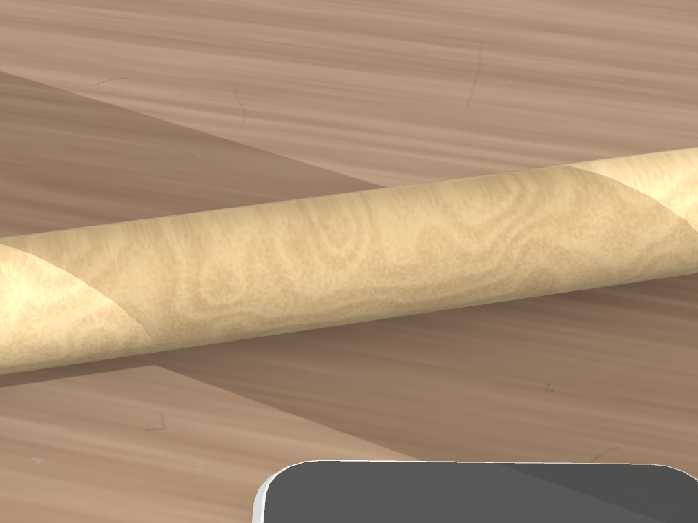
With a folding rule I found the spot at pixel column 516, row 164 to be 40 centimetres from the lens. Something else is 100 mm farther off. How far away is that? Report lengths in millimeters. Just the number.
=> 500
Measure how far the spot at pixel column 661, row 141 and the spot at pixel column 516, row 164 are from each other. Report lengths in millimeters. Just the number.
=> 35
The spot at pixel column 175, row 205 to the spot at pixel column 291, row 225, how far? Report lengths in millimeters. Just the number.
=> 60
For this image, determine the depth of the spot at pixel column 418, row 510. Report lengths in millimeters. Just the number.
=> 291
